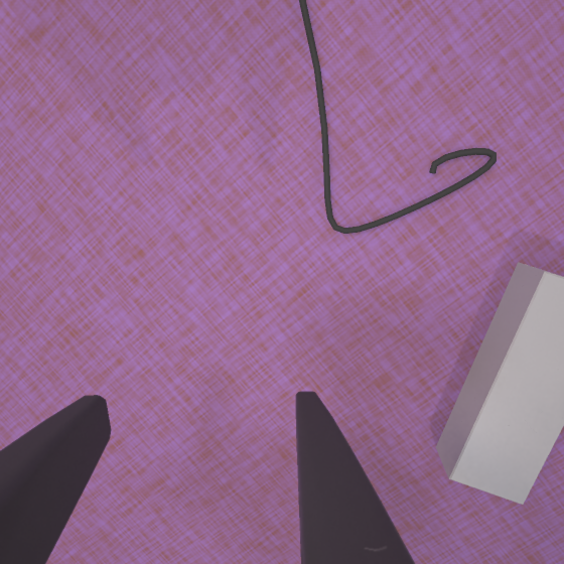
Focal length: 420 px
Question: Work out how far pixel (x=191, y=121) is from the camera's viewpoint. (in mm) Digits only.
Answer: 212

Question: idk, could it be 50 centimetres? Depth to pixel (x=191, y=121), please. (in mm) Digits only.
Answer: 212

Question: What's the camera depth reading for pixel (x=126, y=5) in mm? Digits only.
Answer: 205

